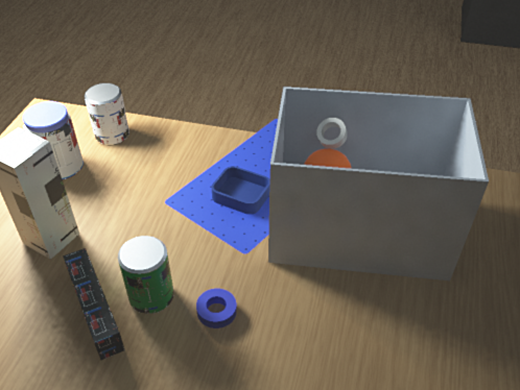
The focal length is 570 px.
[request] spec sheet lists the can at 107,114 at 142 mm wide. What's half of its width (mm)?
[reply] 71
